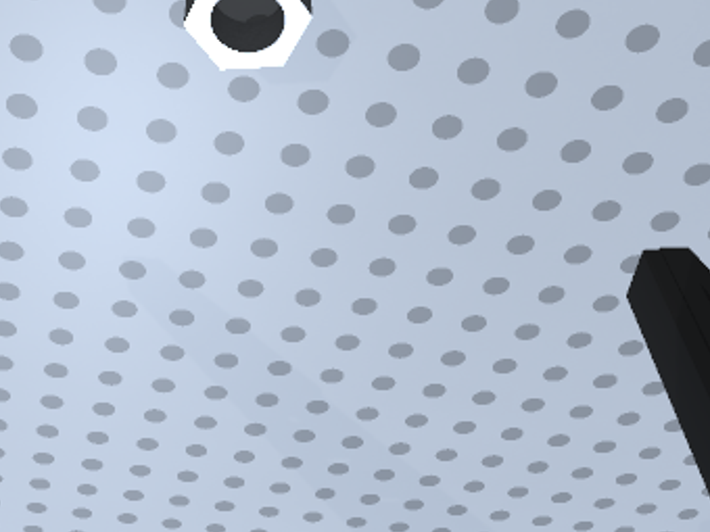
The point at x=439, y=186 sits 0.166 metres from the camera.
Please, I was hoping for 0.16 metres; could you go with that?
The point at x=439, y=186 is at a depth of 0.166 metres.
